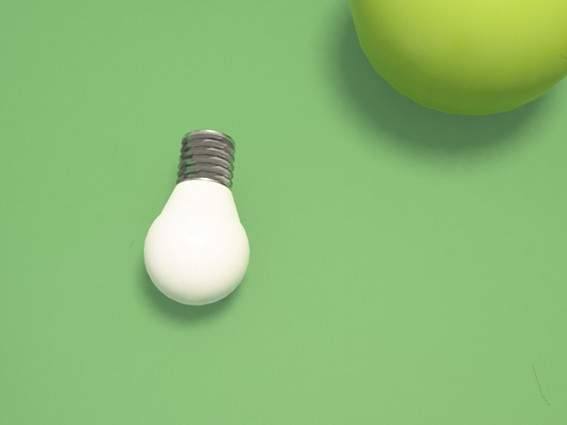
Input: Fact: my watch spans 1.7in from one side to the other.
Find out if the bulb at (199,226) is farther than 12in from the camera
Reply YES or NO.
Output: NO.
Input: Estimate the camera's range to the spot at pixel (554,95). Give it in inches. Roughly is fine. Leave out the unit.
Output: 10
